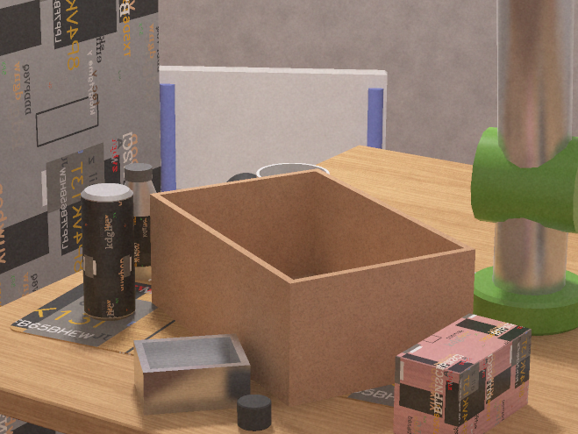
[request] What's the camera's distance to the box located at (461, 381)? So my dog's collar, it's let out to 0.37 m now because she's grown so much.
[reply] Along the camera's viewing axis, the box located at (461, 381) is 1.49 m out.
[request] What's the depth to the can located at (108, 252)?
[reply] The depth of the can located at (108, 252) is 1.76 m.
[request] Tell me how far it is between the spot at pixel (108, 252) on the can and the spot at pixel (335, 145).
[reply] In the real scene, the spot at pixel (108, 252) on the can and the spot at pixel (335, 145) are separated by 1.47 m, point to point.
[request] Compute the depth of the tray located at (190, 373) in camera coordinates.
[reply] Relative to the camera, the tray located at (190, 373) sits at a depth of 1.57 m.
